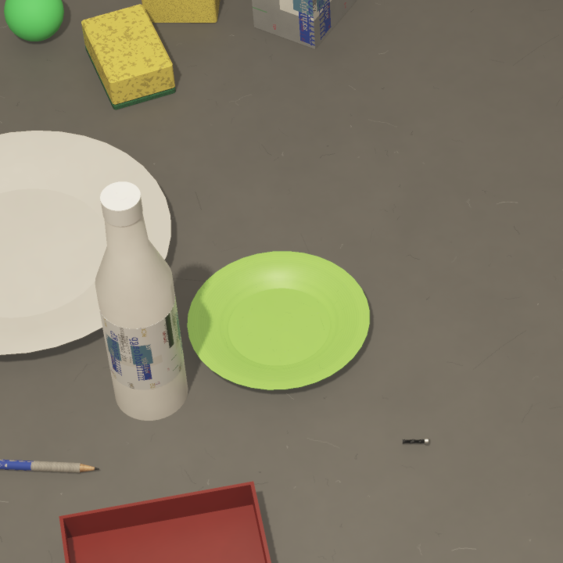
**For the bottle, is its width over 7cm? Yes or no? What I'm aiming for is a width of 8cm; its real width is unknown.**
no

